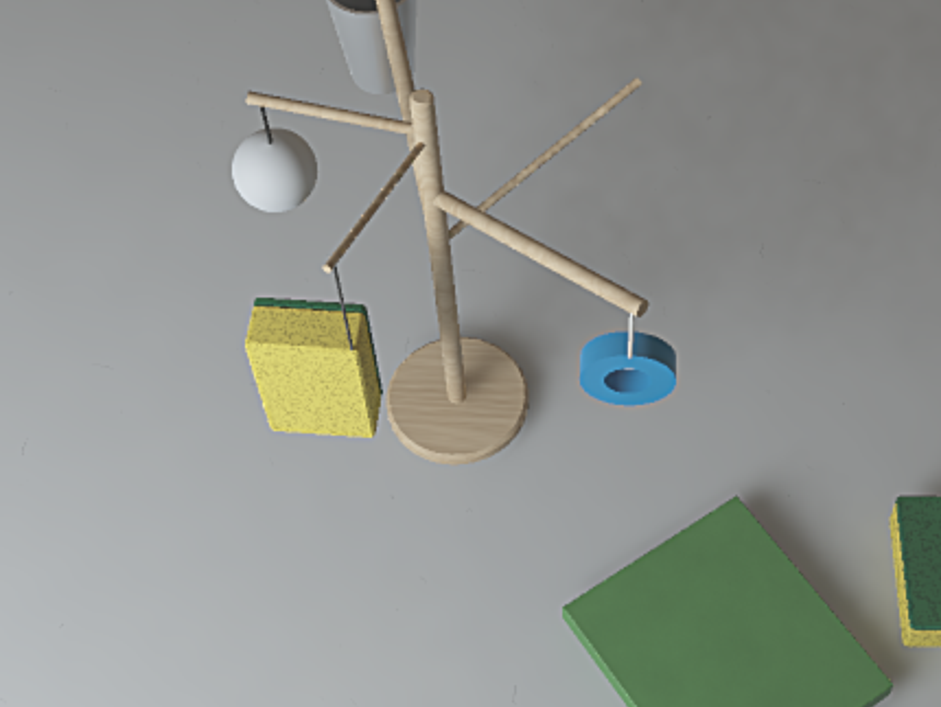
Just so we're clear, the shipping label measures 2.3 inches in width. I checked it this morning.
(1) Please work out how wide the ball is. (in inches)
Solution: ~2.1 inches
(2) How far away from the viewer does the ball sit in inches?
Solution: ~42.8 inches
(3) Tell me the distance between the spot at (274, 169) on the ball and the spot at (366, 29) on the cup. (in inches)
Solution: ~6.7 inches
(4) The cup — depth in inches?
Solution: ~47.6 inches
